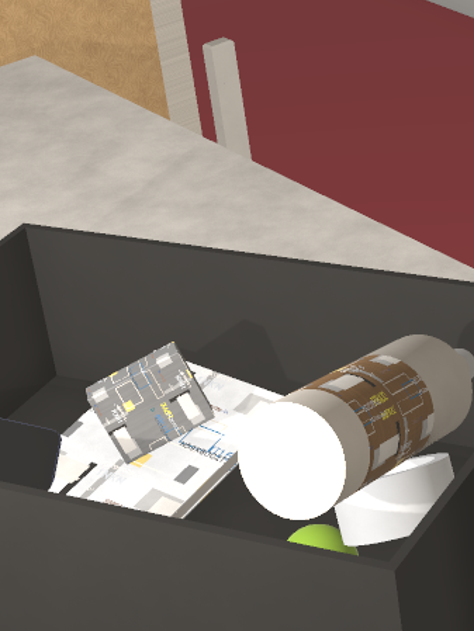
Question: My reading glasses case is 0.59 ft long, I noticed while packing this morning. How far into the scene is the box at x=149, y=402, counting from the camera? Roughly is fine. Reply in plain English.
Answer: Seen from the camera, the box at x=149, y=402 lies at a depth of 6 ft.

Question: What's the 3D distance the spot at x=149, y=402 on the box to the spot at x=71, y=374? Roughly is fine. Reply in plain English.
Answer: From the spot at x=149, y=402 on the box to the spot at x=71, y=374 it is 1 ft.

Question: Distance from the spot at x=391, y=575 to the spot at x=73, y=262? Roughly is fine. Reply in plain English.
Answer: The vector from the spot at x=73, y=262 to the spot at x=391, y=575 has a length of 2 ft.

